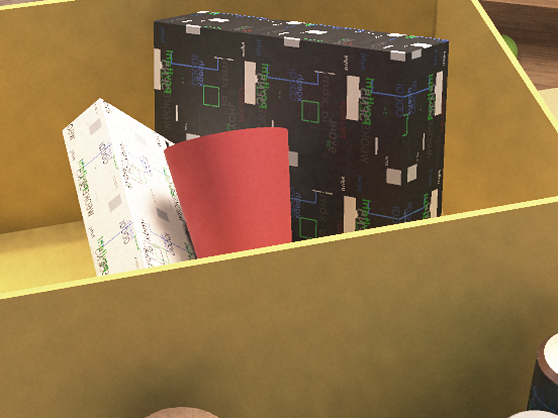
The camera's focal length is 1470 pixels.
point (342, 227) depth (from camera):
39.7 inches.
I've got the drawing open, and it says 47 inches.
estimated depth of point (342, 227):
47 inches.
